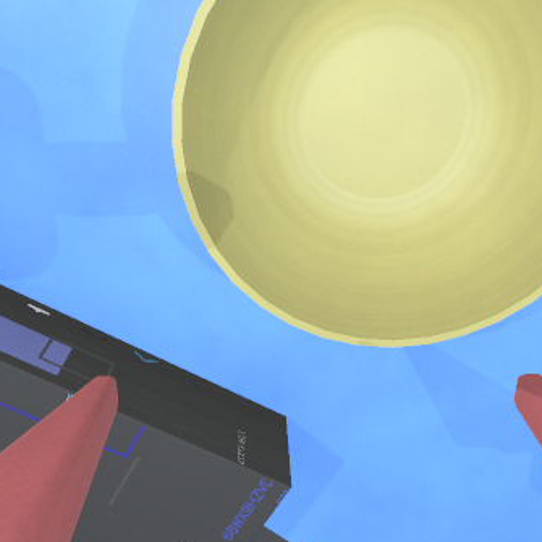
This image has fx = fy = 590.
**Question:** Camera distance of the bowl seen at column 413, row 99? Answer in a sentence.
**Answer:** Measured from the camera, the bowl seen at column 413, row 99 is 221 millimetres away.

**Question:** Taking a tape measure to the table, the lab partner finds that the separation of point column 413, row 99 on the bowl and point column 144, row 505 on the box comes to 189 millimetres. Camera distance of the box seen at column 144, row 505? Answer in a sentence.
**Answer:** The range from the camera to the box seen at column 144, row 505 is 236 millimetres.

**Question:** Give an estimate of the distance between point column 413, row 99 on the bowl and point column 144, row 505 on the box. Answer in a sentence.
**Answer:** The direct distance between point column 413, row 99 on the bowl and point column 144, row 505 on the box works out to 189 millimetres.

